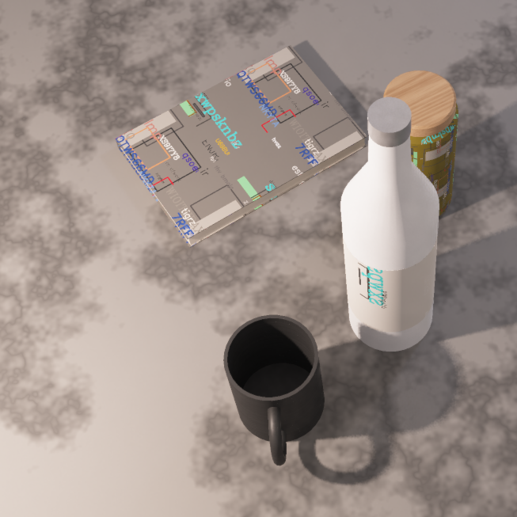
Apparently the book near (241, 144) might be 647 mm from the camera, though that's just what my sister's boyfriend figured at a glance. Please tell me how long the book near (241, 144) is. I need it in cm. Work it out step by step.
Depth ≈ 113.0 cm
Endpoints: (151, 194), (329, 91)
Size in the image = √((329 − 151)² + (194 − 91)²) = 206 px
Focal length ≈ 1170 px
Actual size = depth × size in the image / focal length = 113.0 × 206 / 1170 = 19.9 cm
